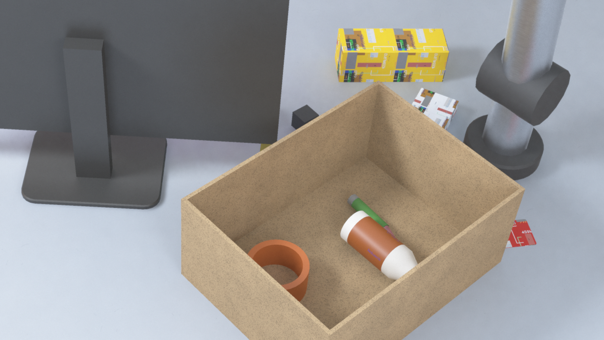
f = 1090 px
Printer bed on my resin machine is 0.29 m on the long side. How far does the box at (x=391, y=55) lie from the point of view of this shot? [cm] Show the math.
Physical span ≈ 20.2 cm
Edges: (335, 55), (448, 55)
Apparent span = 448 - 335 = 113 px
Distance = focal length * physical span / apparent span = 1090 * 20.2 / 113 = 194.8 cm
